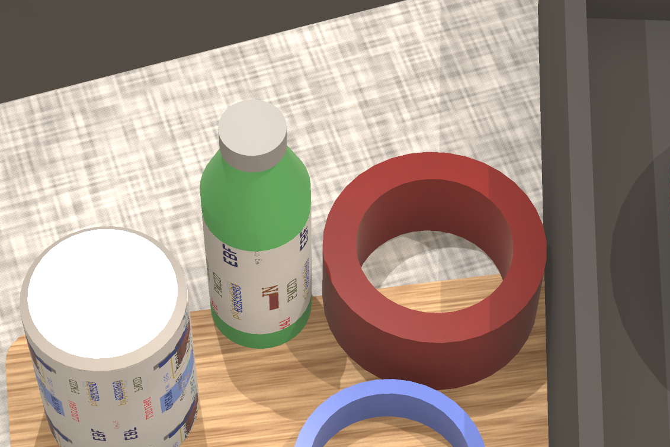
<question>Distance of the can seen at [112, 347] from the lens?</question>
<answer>about 0.876m</answer>
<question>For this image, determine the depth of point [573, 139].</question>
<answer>about 0.923m</answer>
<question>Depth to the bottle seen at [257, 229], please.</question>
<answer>about 0.908m</answer>
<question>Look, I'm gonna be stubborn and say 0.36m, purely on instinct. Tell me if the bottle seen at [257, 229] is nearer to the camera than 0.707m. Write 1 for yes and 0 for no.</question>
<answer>0</answer>
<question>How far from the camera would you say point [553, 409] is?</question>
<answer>about 0.955m</answer>
